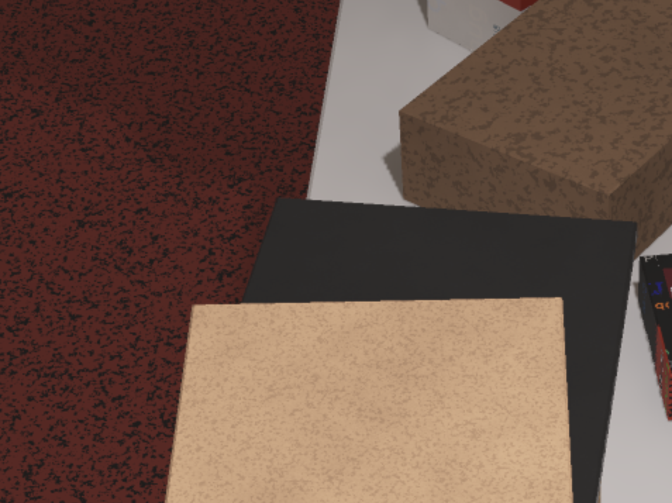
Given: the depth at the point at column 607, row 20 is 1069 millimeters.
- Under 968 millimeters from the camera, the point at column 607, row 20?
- no
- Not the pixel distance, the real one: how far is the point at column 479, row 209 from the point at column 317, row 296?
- 332 millimeters
